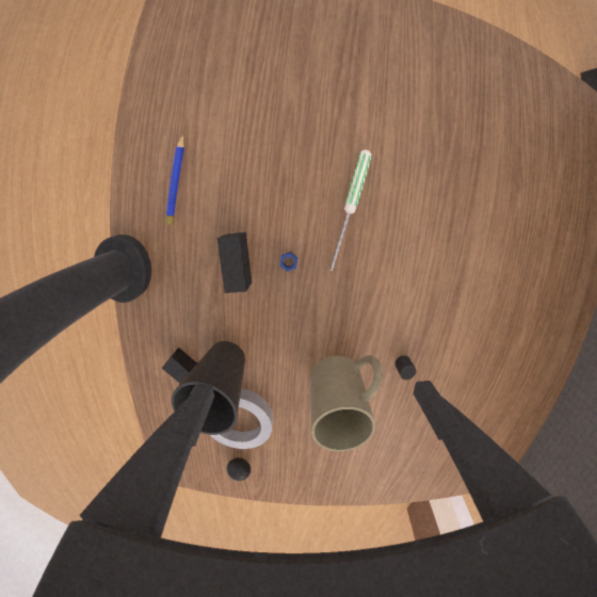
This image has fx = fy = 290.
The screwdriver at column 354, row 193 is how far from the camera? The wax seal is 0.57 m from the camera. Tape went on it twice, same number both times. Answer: 0.302 m.
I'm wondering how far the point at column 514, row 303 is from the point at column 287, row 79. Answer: 0.431 m.
